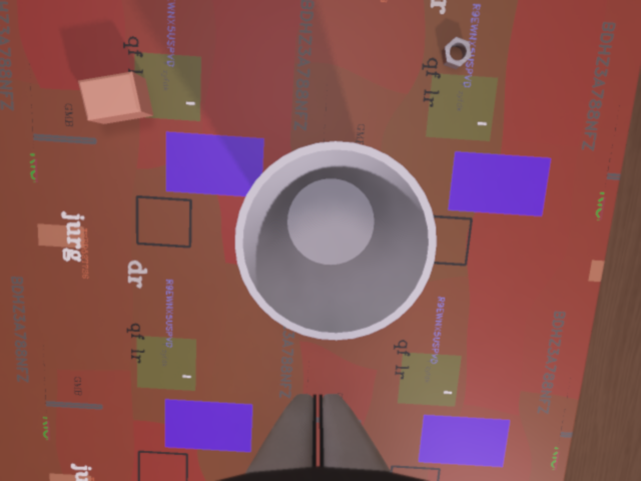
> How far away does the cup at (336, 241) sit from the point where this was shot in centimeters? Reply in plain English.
Its depth is about 23 centimeters.
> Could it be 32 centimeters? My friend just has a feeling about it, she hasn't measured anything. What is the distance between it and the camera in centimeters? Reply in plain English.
About 23 centimeters.
